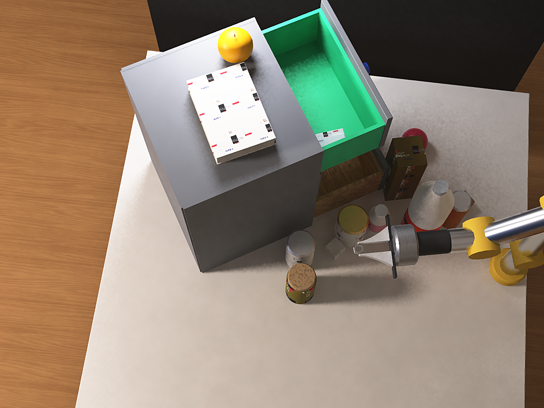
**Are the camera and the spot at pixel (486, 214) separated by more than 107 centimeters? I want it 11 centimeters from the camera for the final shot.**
Yes

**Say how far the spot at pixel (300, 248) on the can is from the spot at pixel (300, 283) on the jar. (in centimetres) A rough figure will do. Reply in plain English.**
In the real scene, the spot at pixel (300, 248) on the can and the spot at pixel (300, 283) on the jar are separated by 9 centimeters, point to point.

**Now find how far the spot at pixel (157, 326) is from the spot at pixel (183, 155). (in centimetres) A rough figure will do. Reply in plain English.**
Going straight from the spot at pixel (183, 155) to the spot at pixel (157, 326) covers 52 centimeters.

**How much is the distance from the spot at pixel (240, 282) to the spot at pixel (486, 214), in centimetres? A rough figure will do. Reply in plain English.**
The distance from the spot at pixel (240, 282) to the spot at pixel (486, 214) is 63 centimeters.

